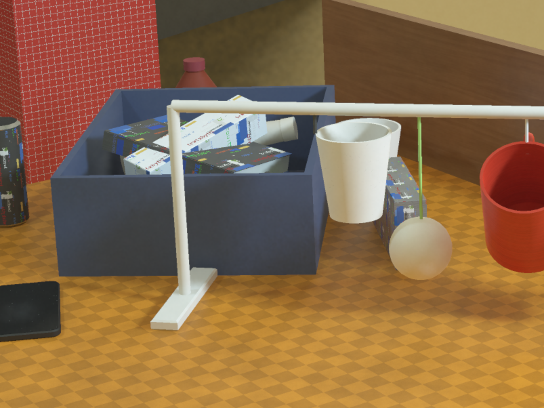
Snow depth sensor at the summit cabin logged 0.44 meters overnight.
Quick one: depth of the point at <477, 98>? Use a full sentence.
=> The depth at the point at <477, 98> is 2.21 meters.
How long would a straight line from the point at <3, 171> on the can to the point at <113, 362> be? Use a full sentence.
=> The vector from the point at <3, 171> on the can to the point at <113, 362> has a length of 0.47 meters.
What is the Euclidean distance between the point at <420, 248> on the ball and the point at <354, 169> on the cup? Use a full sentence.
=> The distance from the point at <420, 248> on the ball to the point at <354, 169> on the cup is 0.11 meters.
